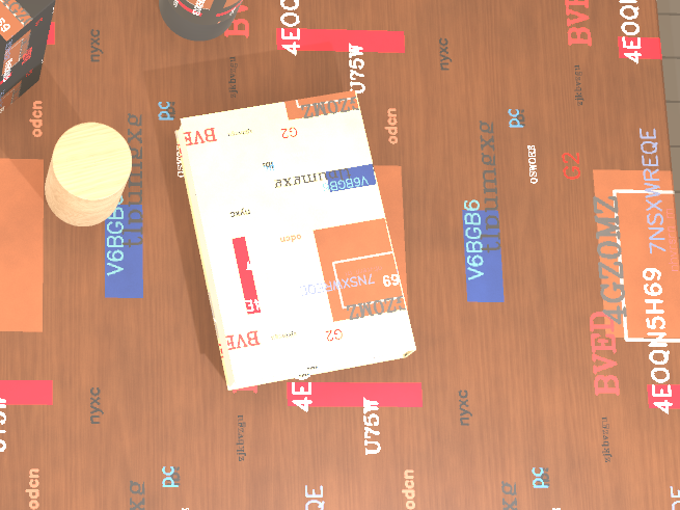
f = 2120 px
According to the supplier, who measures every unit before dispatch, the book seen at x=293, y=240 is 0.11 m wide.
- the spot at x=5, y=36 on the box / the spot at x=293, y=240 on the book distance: 0.23 m
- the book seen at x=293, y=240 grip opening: 0.11 m
